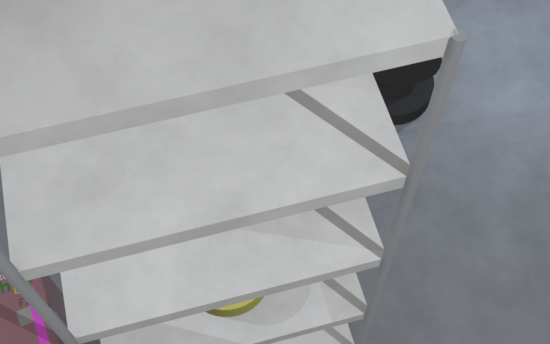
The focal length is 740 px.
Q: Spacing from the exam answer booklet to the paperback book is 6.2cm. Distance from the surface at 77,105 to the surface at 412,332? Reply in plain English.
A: approx 70.5cm
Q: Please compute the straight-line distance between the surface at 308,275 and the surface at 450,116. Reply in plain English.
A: About 56cm, straight-line.
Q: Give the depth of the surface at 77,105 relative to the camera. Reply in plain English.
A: Looks like 38cm.
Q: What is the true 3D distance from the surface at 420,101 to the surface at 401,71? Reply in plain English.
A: Close to 9.9cm.
